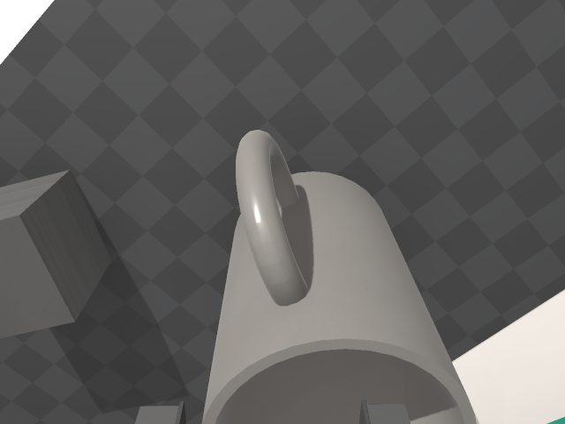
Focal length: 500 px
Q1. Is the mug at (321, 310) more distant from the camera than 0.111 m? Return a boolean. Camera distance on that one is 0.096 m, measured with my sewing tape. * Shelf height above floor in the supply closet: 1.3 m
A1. False

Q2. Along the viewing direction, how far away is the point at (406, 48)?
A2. Approx. 0.15 m

